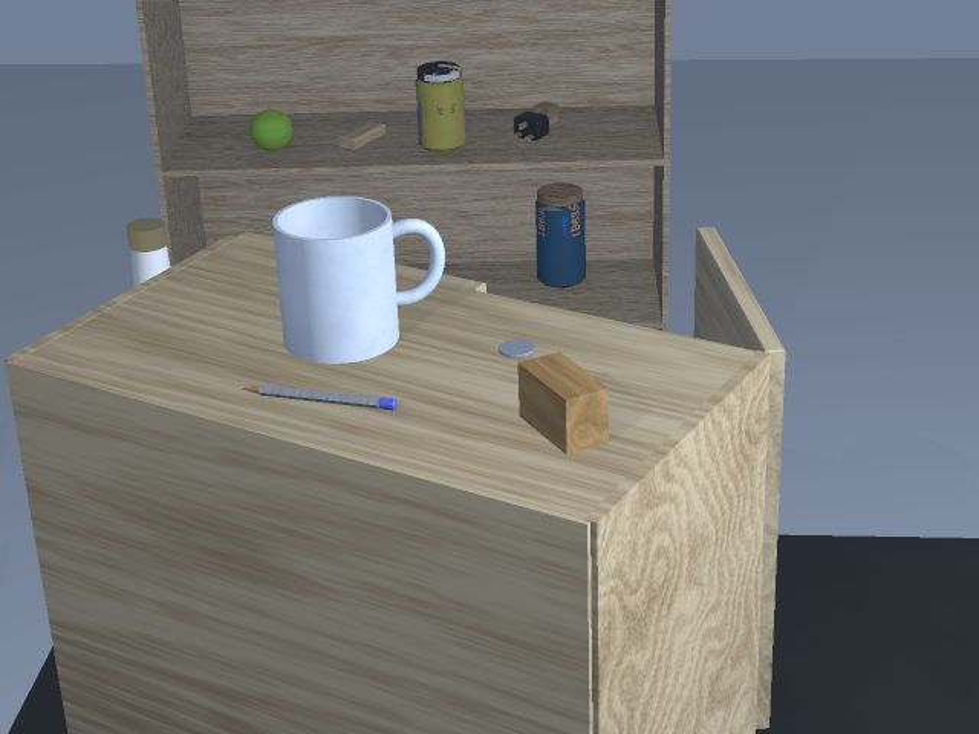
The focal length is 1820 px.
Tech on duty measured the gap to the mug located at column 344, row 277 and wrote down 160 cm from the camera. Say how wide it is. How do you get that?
Distance from the camera ≈ 160.0 cm (as stated)
Edges: (278, 285), (442, 270)
Size in pixels = sqrt((442 - 278)^2 + (285 - 270)^2) = 165 px
Physical size = distance from the camera * size in pixels / focal length = 160.0 * 165 / 1820 = 14.5 cm
